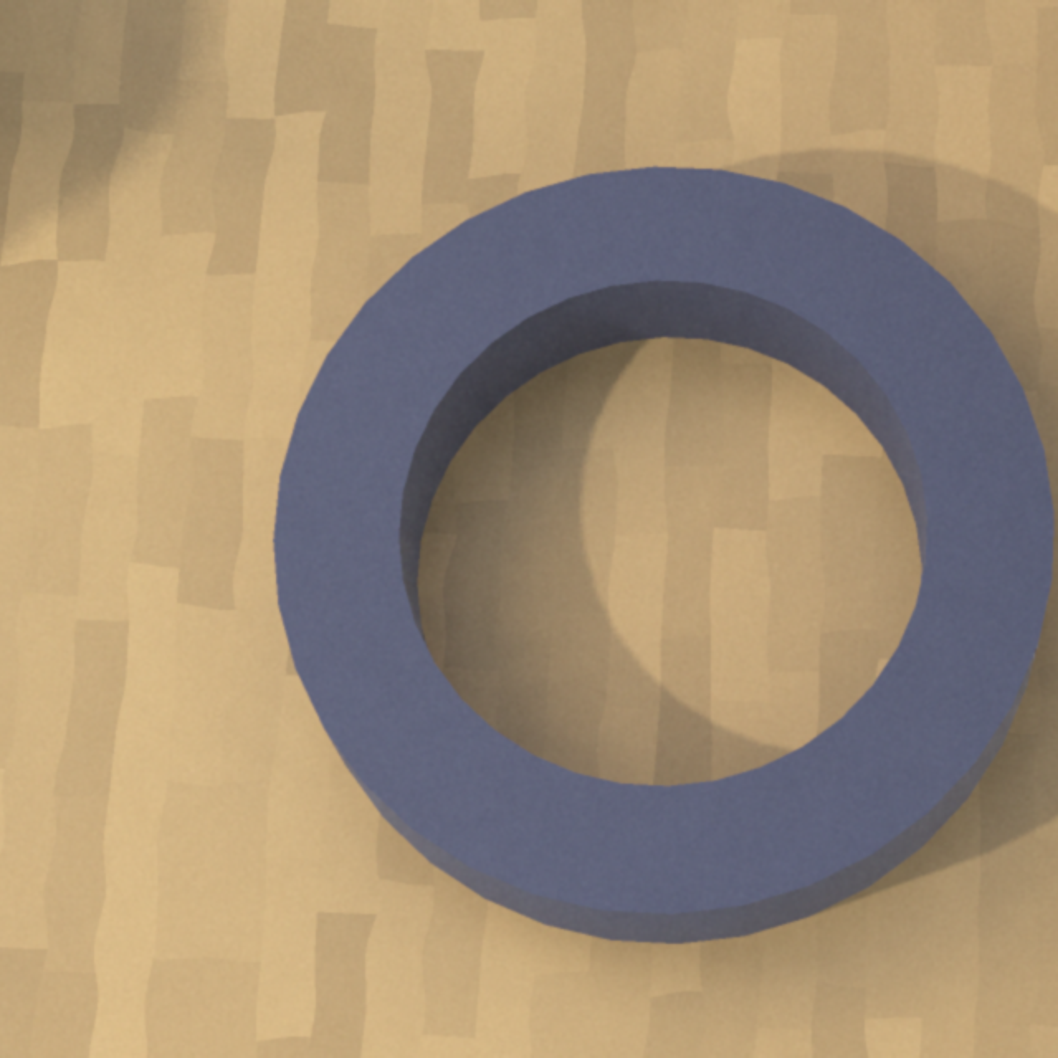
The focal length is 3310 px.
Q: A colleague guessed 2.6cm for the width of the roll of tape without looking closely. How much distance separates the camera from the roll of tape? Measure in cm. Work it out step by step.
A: Real size: about 11.2 cm
Edge pixels: (281, 469), (1038, 637)
Size in the image = sqrt((1038 - 281)^2 + (637 - 469)^2) = 775 px
Distance from the camera = focal length * real size / size in the image = 3310 * 11.2 / 775 = 47.8 cm
